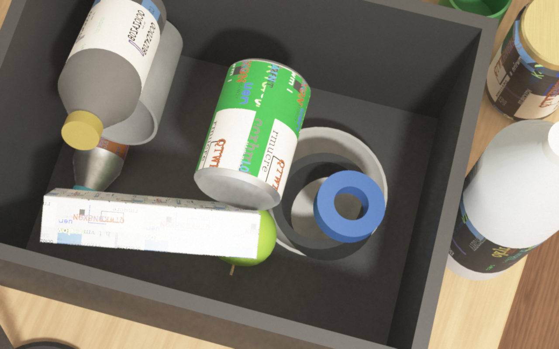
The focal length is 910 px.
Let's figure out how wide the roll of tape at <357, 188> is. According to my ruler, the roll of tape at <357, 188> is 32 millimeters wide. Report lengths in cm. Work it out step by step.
Real size = 3.2 cm, as given
Answer: 3.2 cm
